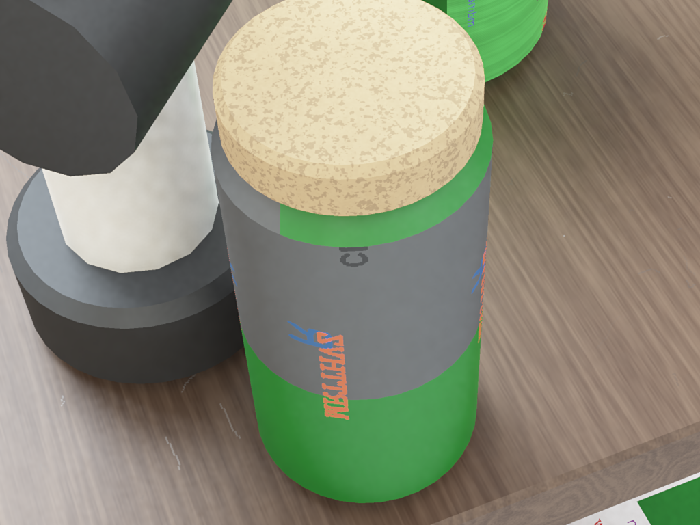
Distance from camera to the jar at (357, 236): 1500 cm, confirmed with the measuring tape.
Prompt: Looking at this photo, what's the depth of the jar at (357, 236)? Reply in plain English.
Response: 1500 cm can't be right. It looks like about 28.2 cm.

